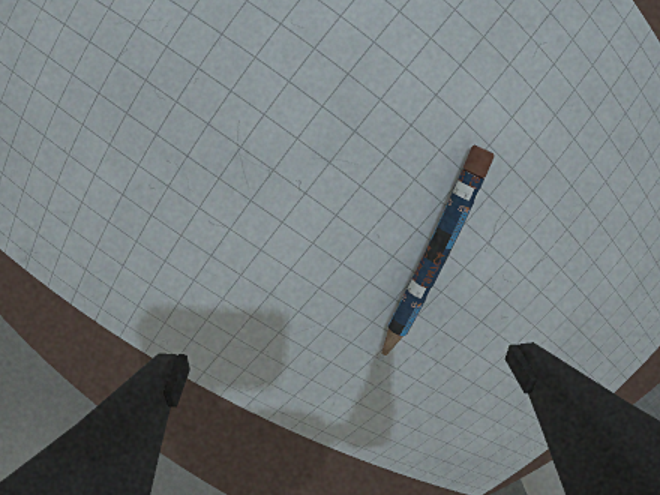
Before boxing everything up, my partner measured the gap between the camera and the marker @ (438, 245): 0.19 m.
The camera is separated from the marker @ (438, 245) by 0.19 m.
